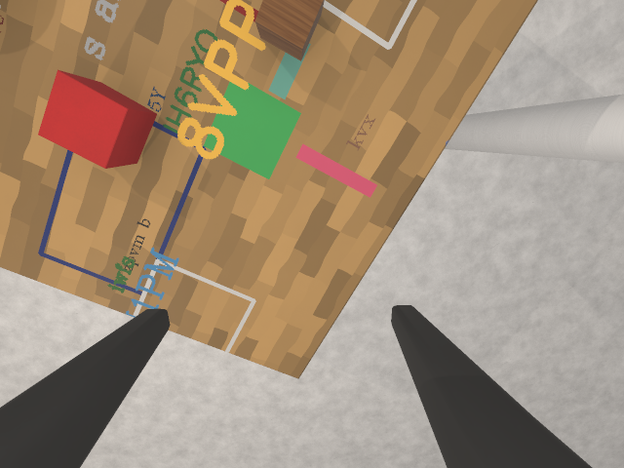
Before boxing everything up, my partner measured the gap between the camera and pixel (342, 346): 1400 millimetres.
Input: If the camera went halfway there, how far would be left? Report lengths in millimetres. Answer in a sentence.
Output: That would be 700 millimetres.
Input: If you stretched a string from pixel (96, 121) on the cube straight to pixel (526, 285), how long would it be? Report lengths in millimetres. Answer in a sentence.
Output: It comes to 1646 millimetres.
